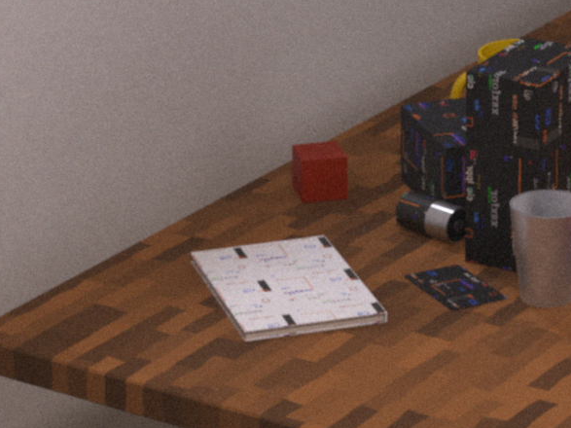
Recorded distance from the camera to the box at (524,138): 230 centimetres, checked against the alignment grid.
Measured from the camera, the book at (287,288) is 230 centimetres away.
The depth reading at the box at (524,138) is 230 centimetres.
